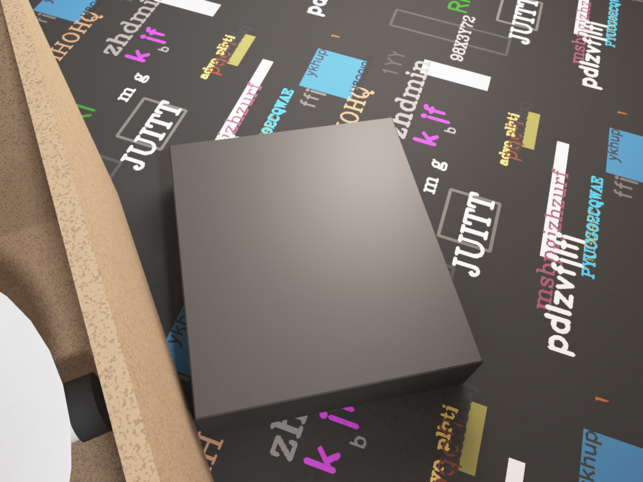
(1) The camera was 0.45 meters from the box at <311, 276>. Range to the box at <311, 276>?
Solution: 0.45 meters
